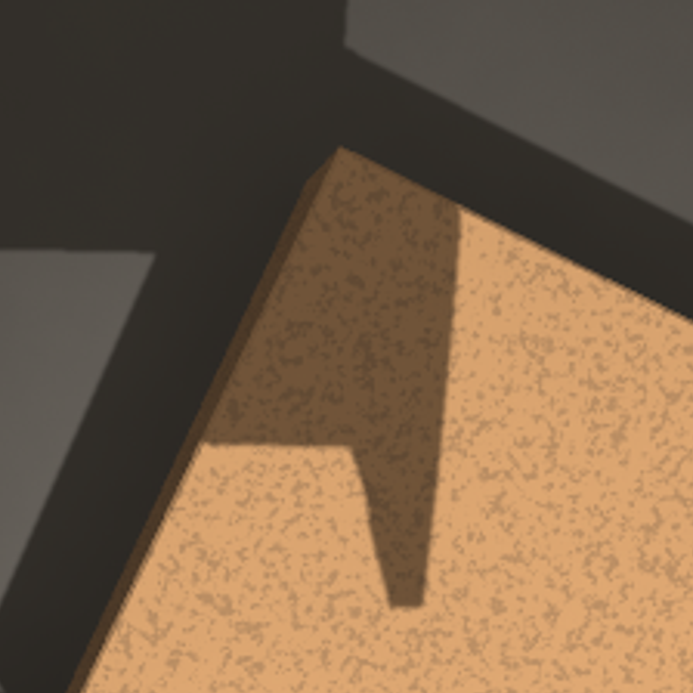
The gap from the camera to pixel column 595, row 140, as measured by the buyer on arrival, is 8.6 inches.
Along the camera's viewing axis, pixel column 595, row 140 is 8.6 inches out.
